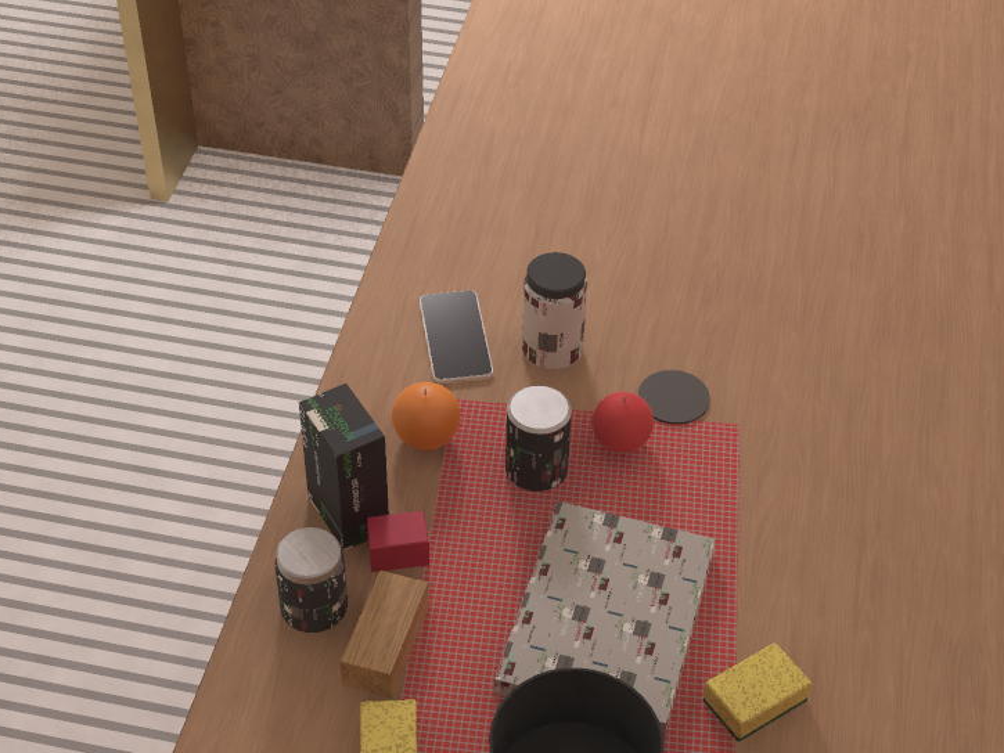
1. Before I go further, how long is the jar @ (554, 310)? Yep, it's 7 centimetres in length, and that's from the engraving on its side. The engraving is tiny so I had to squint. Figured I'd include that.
7 centimetres.
